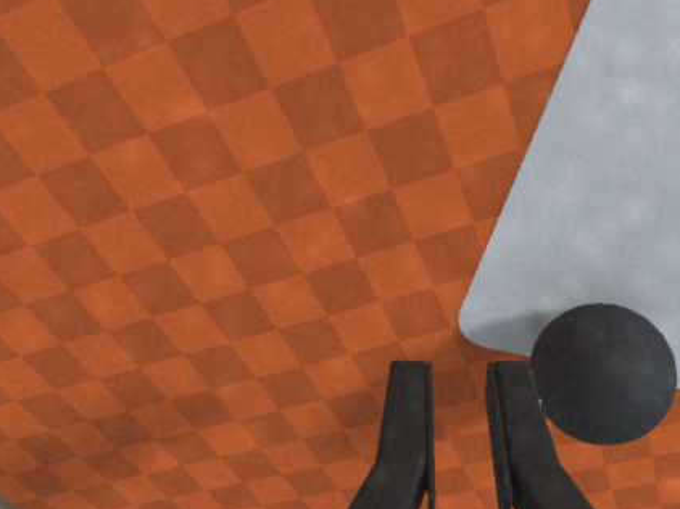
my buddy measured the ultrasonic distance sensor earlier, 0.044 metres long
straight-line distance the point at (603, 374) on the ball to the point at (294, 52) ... 0.116 metres.
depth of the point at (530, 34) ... 0.14 metres.
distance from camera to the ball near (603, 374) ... 0.152 metres.
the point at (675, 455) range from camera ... 0.222 metres.
